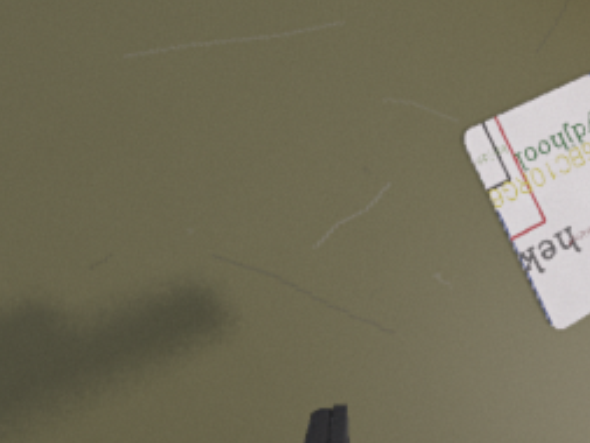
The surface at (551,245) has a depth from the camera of 16 cm.
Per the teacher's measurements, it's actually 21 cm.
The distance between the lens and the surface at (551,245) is 21 cm.
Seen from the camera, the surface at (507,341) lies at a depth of 21 cm.
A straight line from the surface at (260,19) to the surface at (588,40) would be 11 cm long.
